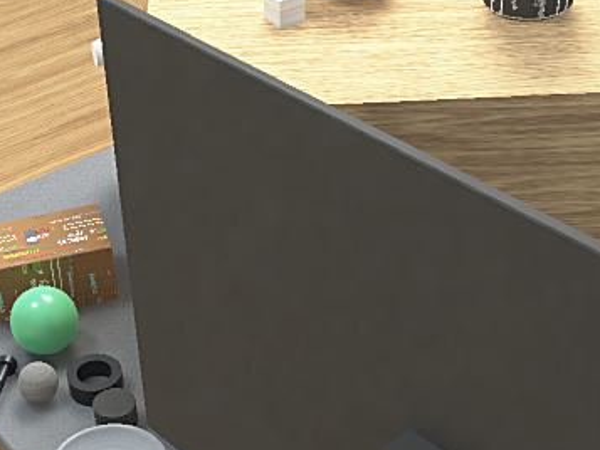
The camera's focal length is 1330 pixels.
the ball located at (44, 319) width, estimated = 6.2cm
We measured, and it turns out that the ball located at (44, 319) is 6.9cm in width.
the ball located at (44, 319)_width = 6.9cm
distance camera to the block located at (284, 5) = 109.2cm
